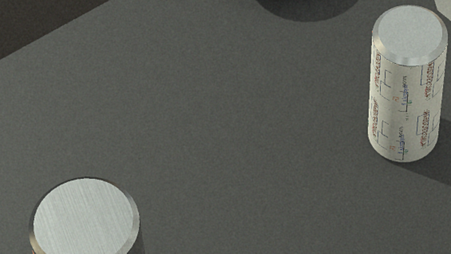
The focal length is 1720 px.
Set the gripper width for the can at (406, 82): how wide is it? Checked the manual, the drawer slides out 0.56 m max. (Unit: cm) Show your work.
Distance ≈ 122.9 cm
Opposite edges: (370, 82), (442, 85)
Span in the image = sqrt((442 - 370)^2 + (85 - 82)^2) = 72 px
Actual span = distance * span in the image / focal length = 122.9 * 72 / 1720 = 5.1 cm
